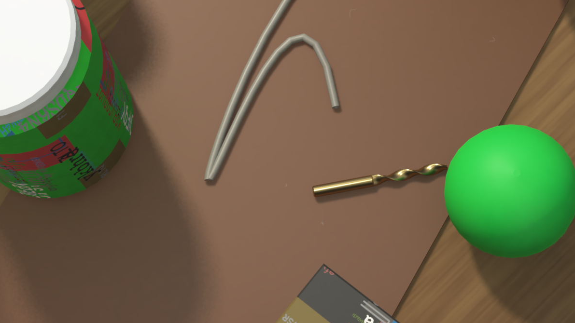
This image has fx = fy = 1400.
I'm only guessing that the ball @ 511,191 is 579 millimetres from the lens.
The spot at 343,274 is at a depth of 727 millimetres.
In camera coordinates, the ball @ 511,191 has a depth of 665 millimetres.
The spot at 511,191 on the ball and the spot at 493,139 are 30 millimetres apart.
